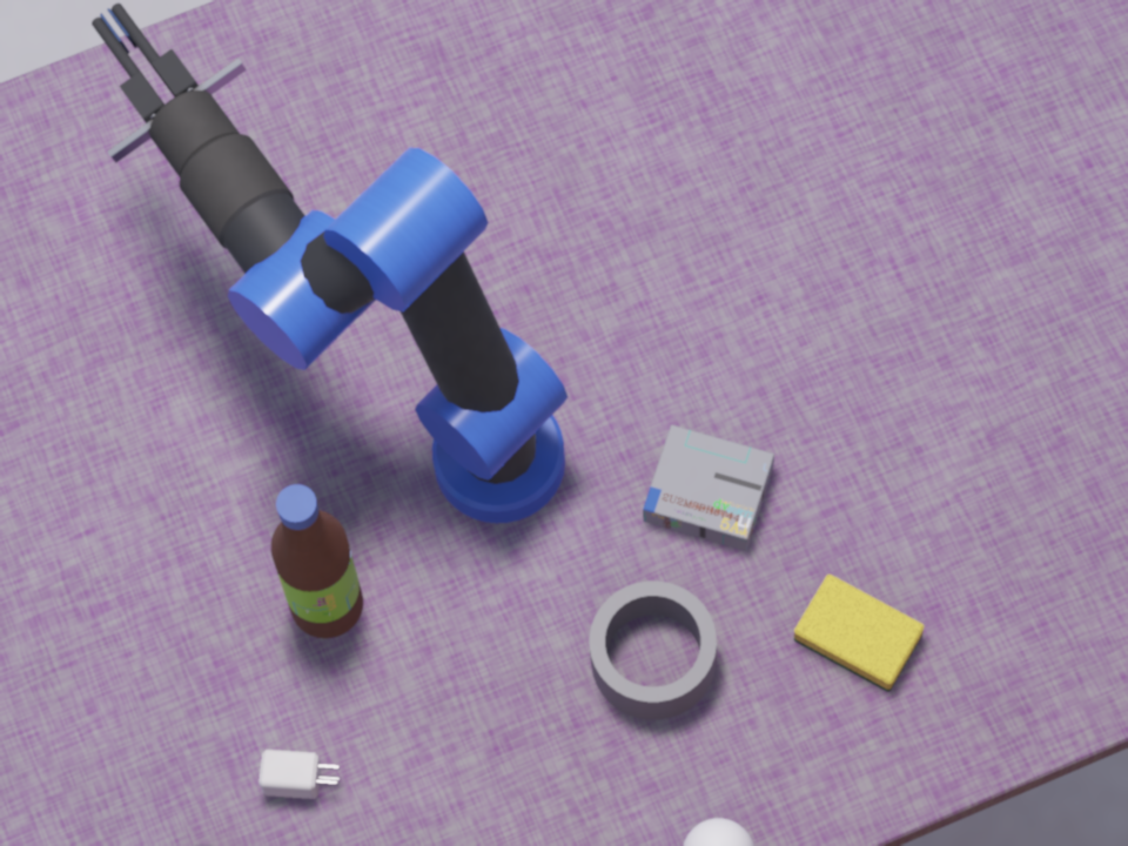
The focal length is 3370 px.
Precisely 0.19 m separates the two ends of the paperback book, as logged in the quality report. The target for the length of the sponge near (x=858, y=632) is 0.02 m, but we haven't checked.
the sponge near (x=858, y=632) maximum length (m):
0.09
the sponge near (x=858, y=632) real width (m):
0.06
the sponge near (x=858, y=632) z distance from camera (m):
2.69
